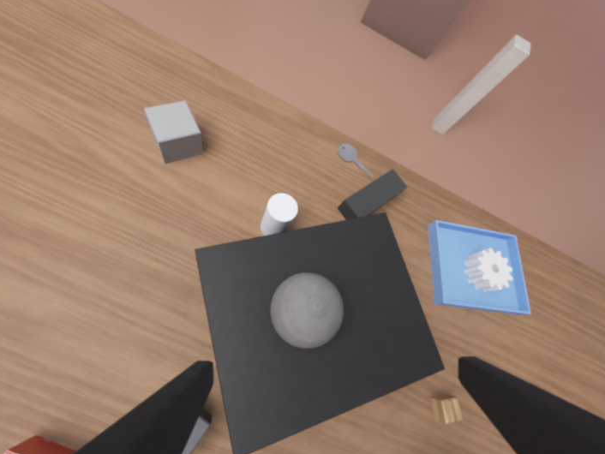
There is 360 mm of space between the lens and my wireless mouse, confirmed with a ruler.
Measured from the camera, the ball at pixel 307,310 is 206 mm away.
